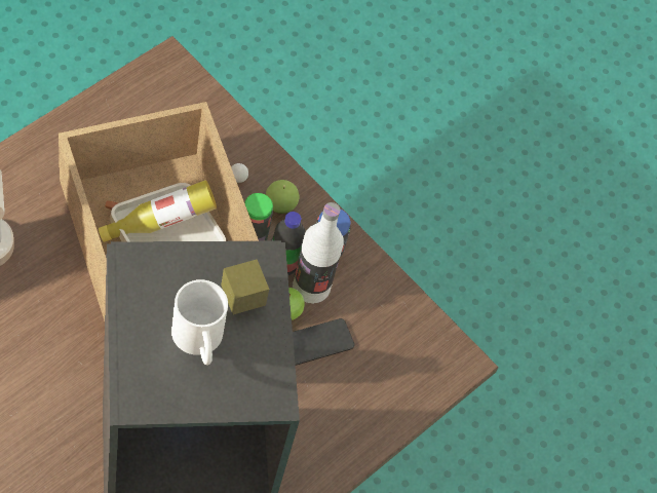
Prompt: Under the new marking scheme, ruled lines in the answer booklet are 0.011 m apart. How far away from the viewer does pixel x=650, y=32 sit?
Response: I'd say 4.77 m.

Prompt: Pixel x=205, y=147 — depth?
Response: It's 3.17 m away.

